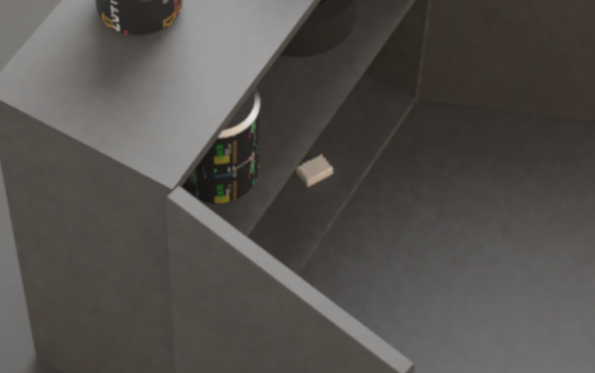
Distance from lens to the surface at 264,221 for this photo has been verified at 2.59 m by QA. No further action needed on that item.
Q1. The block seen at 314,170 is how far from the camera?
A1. 2.62 m

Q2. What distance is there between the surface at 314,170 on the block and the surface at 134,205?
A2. 0.66 m

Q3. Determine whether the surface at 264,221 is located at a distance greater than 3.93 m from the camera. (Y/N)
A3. N

